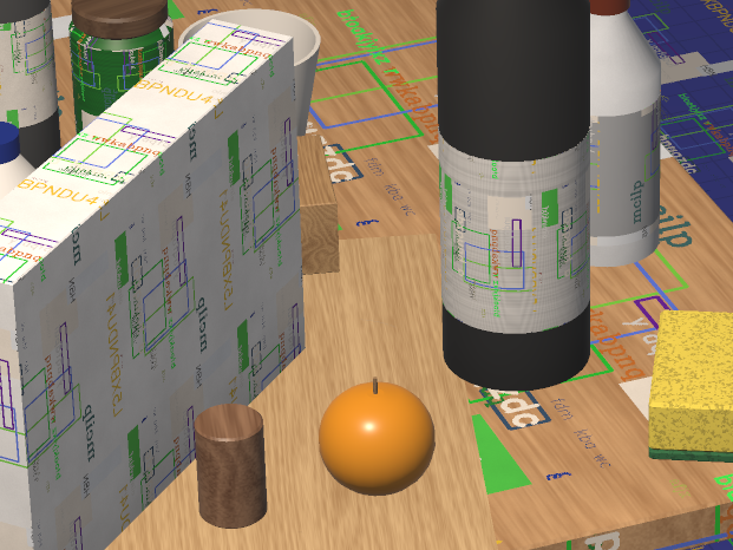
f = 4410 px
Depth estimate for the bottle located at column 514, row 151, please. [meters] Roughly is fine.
about 2.5 m
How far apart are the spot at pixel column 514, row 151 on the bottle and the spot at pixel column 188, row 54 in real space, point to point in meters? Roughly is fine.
about 0.2 m
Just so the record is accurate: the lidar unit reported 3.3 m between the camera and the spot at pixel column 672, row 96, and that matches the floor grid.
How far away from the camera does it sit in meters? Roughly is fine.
3.3 m
